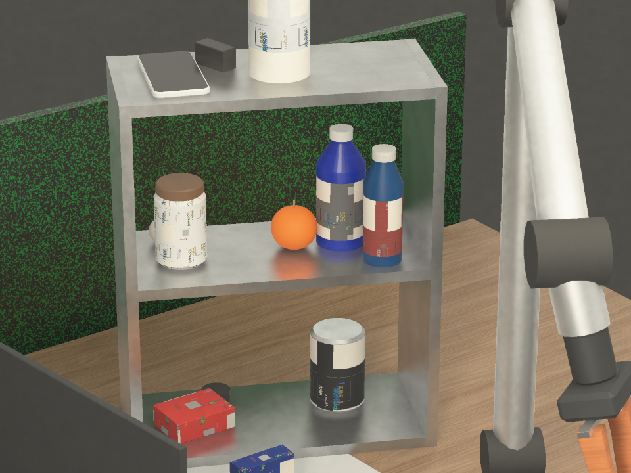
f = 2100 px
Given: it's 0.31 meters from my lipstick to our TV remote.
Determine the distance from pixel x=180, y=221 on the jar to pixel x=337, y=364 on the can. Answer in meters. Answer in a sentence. The 3D distance between pixel x=180, y=221 on the jar and pixel x=337, y=364 on the can comes to 0.32 meters.
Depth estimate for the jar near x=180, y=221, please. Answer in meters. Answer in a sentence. The range from the camera to the jar near x=180, y=221 is 2.63 meters.
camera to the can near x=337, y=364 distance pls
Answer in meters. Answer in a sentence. The camera sees the can near x=337, y=364 at a depth of 2.8 meters.
